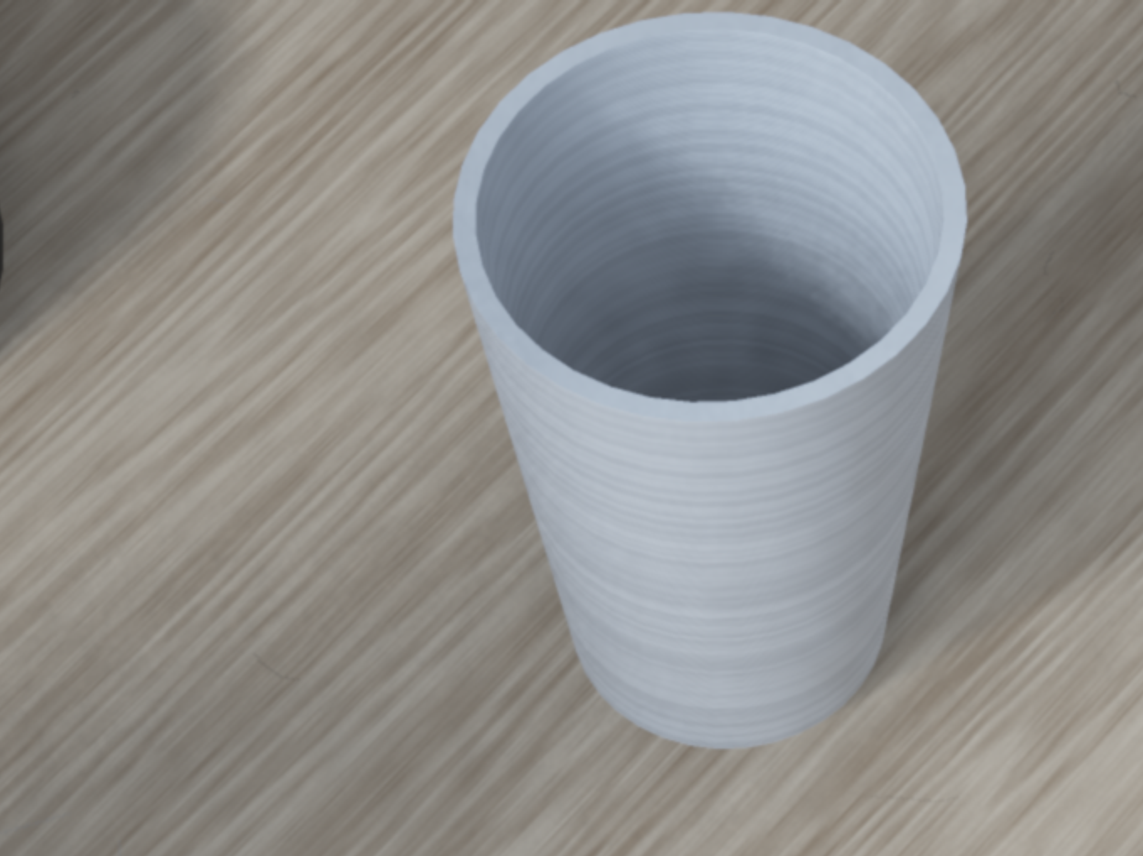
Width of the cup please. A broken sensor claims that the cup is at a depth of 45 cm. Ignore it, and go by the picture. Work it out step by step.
Depth: about 59.1 cm
Endpoints: (479, 329), (926, 420)
Span in pixels = sqrt((926 - 479)^2 + (420 - 329)^2) = 456 px
Focal length: about 4430 px
Physical span = depth * span in pixels / focal length = 59.1 * 456 / 4430 = 6.1 cm
